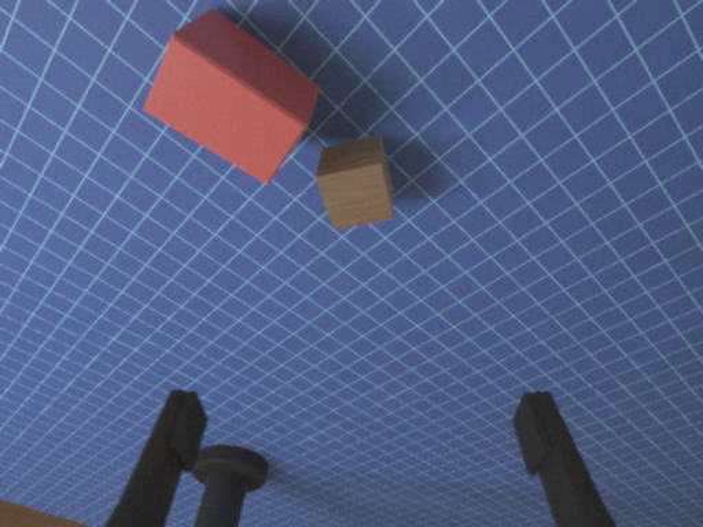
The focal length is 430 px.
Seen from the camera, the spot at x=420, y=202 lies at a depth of 274 mm.
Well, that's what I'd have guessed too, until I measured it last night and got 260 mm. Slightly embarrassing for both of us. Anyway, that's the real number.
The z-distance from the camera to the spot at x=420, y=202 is 260 mm.
